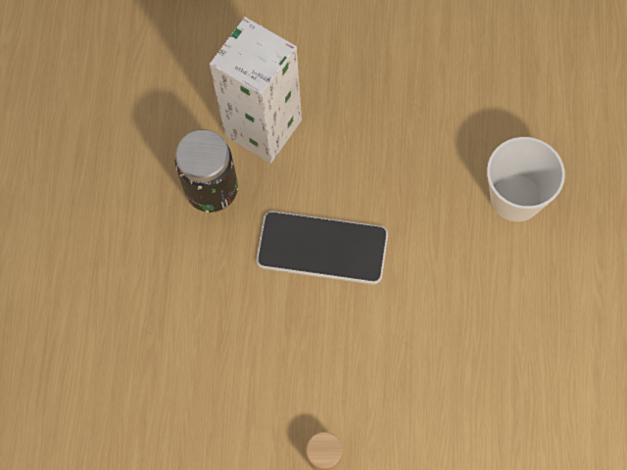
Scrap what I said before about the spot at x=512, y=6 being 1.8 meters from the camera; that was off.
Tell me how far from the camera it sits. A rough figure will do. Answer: 1.6 meters
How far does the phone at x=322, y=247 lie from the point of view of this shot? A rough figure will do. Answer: 1.5 meters
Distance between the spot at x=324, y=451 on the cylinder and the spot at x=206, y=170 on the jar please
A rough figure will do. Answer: 0.3 meters
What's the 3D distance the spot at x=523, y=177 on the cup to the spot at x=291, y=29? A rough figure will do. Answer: 0.4 meters
